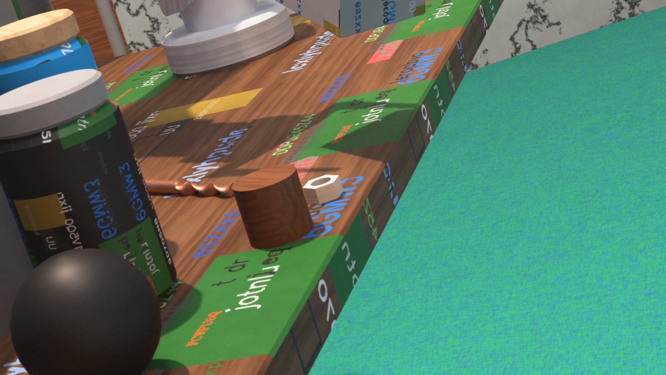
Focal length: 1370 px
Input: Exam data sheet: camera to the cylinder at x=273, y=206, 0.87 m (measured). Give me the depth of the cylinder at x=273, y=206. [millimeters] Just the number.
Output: 870
